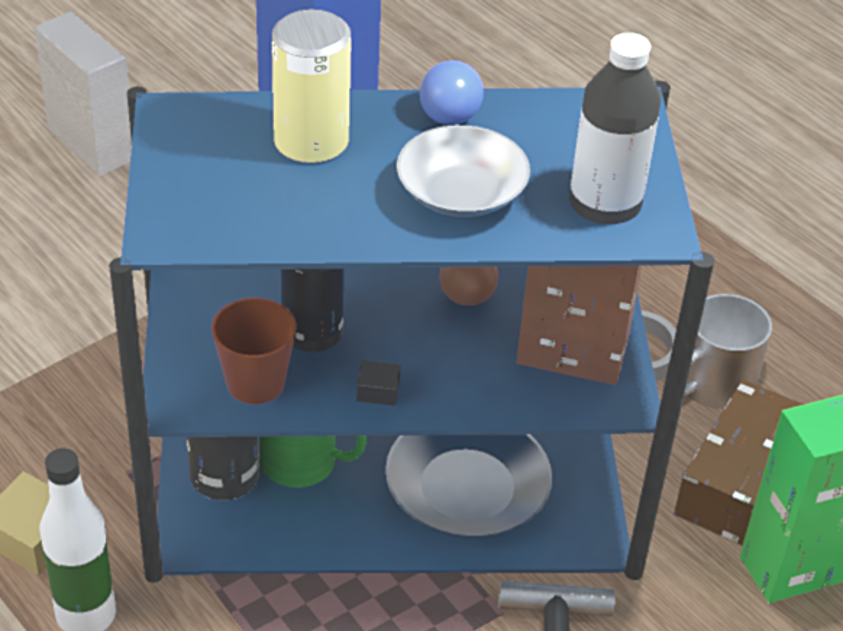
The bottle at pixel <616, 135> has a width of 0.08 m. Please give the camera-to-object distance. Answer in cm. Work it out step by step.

Actual size ~ 8.0 cm (given)
Opposite edges: (580, 122), (653, 134)
Apparent size = sqrt((653 - 580)**2 + (134 - 122)**2) = 74 px
Focal length ~ 1730 px
Depth = focal length * actual size / apparent size = 1730 * 8.0 / 74 = 187.0 cm
